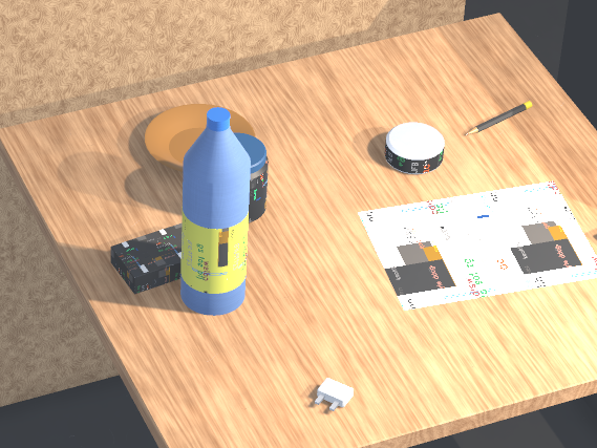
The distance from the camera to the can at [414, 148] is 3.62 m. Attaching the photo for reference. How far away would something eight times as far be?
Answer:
That would be 28.96 m.
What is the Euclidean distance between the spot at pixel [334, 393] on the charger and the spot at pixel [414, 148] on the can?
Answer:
I get 0.5 m.
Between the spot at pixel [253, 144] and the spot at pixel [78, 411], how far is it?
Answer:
Straight line: 0.89 m.
